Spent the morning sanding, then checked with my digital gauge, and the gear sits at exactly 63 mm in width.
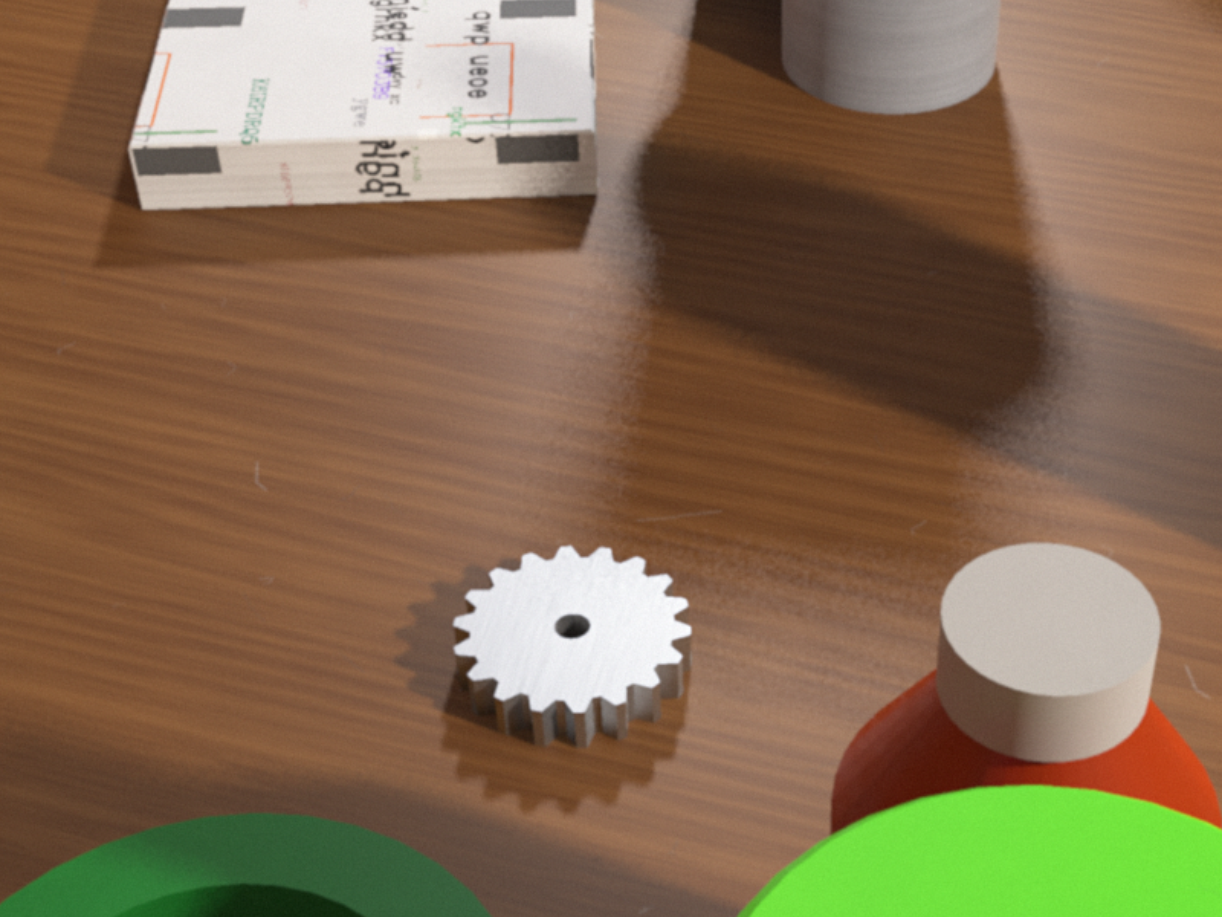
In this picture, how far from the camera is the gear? 574 mm
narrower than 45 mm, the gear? No
